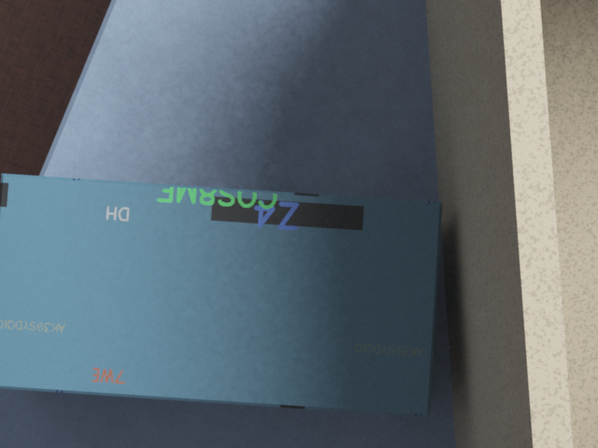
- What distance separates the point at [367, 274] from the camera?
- 19.8 inches
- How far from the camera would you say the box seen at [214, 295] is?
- 19.8 inches
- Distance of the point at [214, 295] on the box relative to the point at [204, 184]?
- 3.4 inches
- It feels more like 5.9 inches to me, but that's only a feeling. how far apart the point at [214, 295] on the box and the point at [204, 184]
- 3.4 inches
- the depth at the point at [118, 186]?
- 19.9 inches
